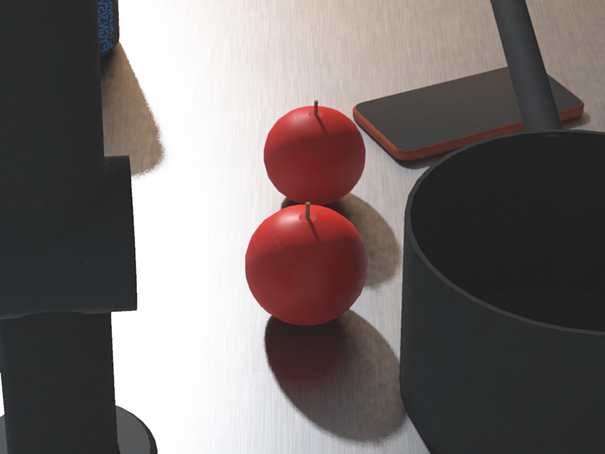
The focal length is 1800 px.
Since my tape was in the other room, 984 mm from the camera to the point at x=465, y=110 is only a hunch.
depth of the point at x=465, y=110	1285 mm
